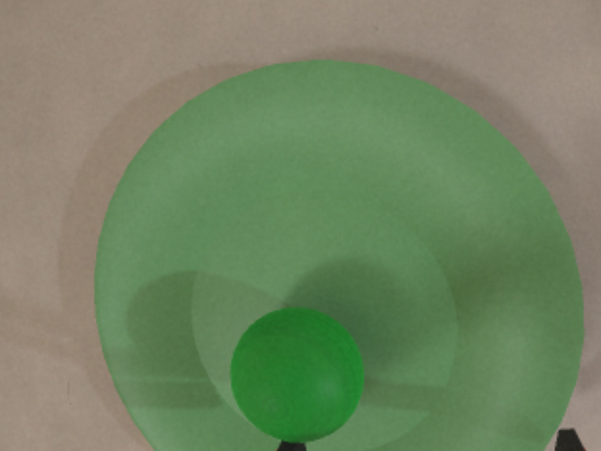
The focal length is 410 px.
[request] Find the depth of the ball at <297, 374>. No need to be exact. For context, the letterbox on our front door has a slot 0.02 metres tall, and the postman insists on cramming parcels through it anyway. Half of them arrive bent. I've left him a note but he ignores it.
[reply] around 0.09 metres
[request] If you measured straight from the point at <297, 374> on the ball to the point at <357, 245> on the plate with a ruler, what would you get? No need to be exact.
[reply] around 0.04 metres
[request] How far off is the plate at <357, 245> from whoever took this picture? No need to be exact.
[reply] around 0.12 metres
